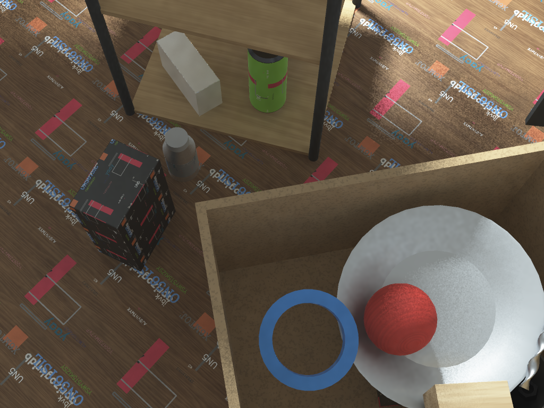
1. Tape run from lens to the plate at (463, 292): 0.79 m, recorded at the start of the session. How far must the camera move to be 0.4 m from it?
Going by the figure you gave, it's 0.39 m.
